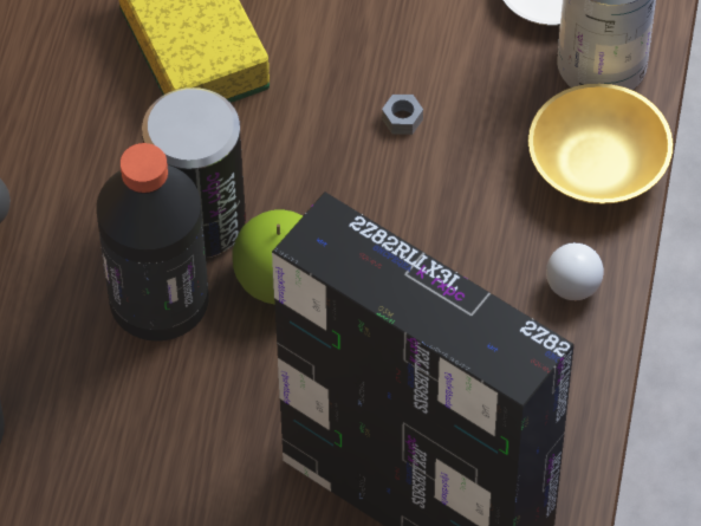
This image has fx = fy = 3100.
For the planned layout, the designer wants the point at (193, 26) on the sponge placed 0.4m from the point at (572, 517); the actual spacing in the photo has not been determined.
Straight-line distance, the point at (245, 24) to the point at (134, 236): 0.3m.
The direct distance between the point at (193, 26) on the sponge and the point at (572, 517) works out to 0.5m.
